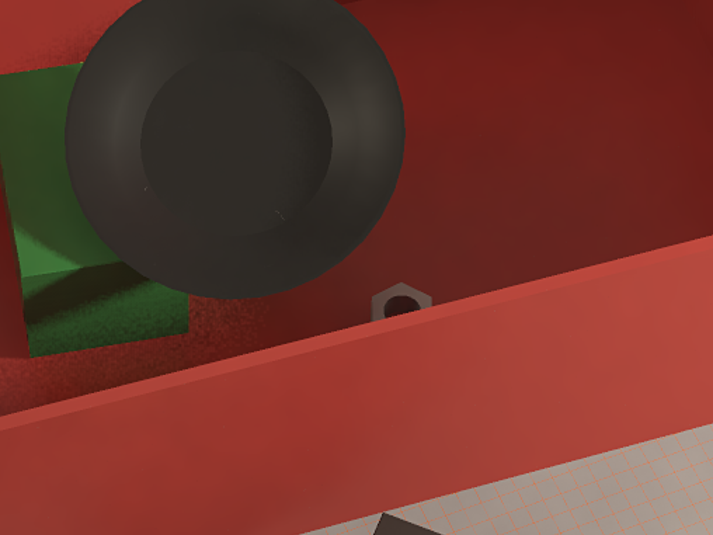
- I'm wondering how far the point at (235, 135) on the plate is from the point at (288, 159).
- Taking depth into account, the point at (235, 135) on the plate and the point at (288, 159) are 0.04 m apart.
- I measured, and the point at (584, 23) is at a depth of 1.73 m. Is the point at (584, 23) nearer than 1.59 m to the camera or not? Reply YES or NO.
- NO
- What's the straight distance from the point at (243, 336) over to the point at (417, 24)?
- A string stretched from the point at (243, 336) to the point at (417, 24) would measure 0.3 m.
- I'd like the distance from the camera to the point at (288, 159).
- The point at (288, 159) has a depth from the camera of 1.49 m.
